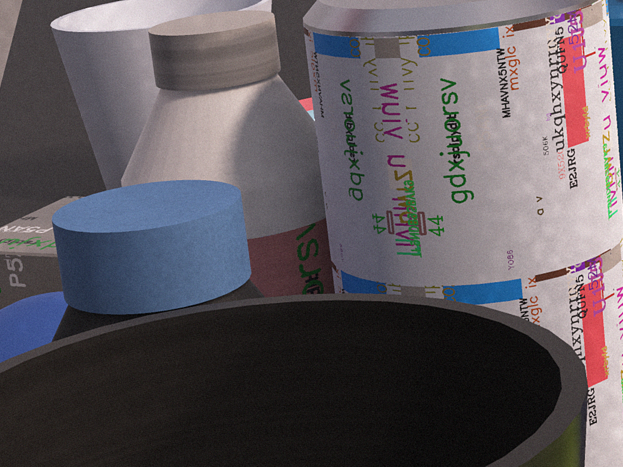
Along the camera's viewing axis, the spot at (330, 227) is 416 millimeters out.
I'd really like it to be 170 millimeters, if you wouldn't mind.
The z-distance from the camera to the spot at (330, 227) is 416 millimeters.
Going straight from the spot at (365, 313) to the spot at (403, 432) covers 17 millimeters.
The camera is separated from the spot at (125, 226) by 285 millimeters.
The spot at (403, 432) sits 259 millimeters from the camera.
